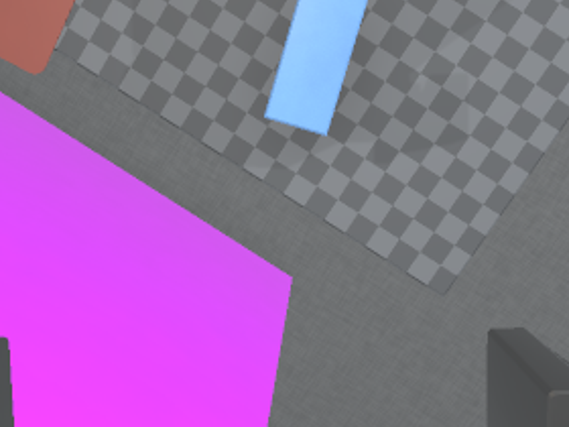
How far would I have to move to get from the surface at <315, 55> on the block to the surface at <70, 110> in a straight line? They're about 1140 mm apart.
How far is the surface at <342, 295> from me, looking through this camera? I'd say 1382 mm.
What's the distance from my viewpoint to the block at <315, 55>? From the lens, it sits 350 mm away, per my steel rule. The camera is 350 mm from the block at <315, 55>.
